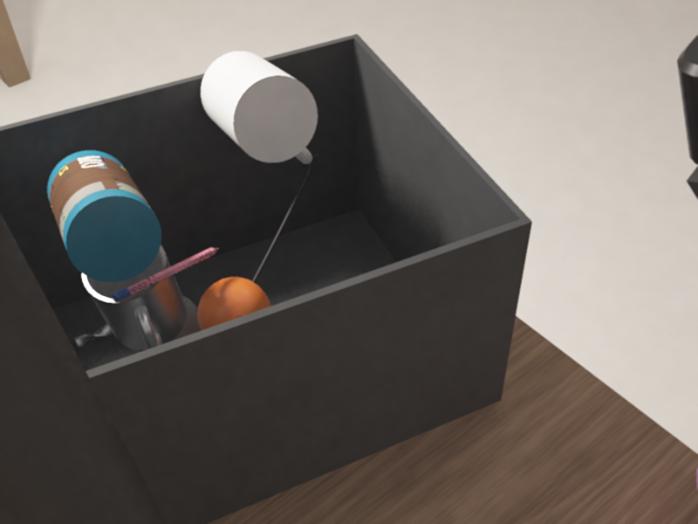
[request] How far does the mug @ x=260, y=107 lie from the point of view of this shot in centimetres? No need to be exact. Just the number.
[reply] 66
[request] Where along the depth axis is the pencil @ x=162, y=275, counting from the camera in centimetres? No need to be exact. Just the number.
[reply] 65
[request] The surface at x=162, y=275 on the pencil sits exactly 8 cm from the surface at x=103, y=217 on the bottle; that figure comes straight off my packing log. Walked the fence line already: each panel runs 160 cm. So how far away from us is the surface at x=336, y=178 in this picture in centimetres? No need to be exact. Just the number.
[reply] 85
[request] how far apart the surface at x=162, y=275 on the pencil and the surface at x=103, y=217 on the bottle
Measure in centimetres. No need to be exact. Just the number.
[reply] 8
